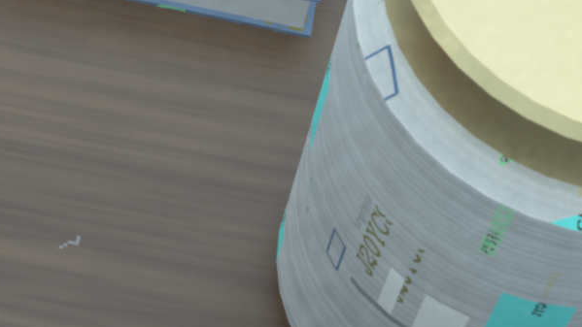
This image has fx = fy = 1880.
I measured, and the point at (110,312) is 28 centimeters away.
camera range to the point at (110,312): 28 centimeters
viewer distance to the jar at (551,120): 20.9 centimeters
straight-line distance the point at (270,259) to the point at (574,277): 7.2 centimeters
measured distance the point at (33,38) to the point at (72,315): 5.1 centimeters
